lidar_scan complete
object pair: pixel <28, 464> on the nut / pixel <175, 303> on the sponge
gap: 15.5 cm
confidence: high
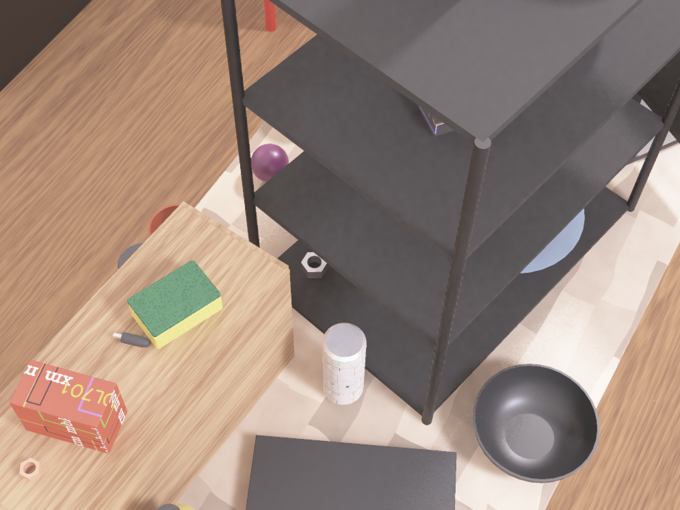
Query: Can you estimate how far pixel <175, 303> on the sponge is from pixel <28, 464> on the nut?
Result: 15.5 cm
